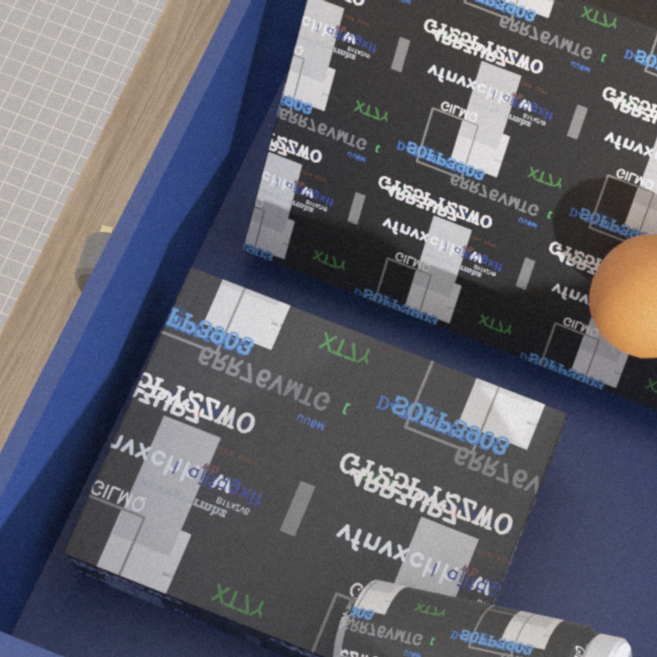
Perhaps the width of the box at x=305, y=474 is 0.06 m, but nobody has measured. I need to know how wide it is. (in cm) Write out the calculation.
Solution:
Depth ≈ 131.8 cm
Edges: (124, 415), (508, 567)
Size in pixels = √((508 - 124)² + (567 - 415)²) = 413 px
Focal length ≈ 2490 px
Real size = depth × size in pixels / focal length = 131.8 × 413 / 2490 = 21.9 cm
